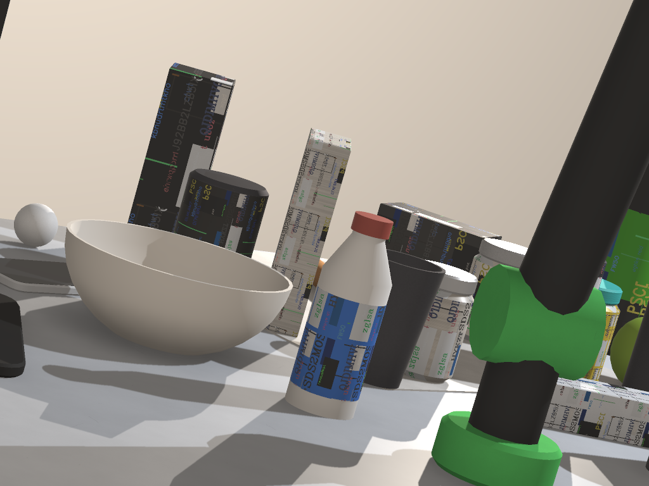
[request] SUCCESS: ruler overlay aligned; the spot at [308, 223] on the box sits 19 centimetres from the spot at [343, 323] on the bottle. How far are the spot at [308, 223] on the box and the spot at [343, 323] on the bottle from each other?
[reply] 19 centimetres.
